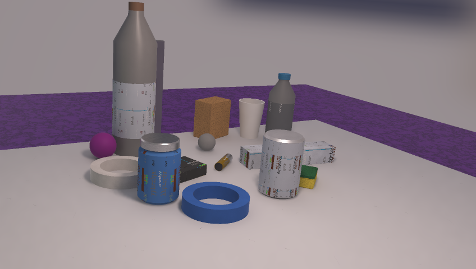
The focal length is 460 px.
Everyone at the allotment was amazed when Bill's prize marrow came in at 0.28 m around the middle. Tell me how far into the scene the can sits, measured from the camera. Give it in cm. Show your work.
Real size: about 12.3 cm
Opposite edges: (276, 198), (285, 130)
Size in the image = sqrt((285 - 276)^2 + (198 - 130)^2) = 69 px
Depth = focal length * real size / size in the image = 460 * 12.3 / 69 = 82.0 cm
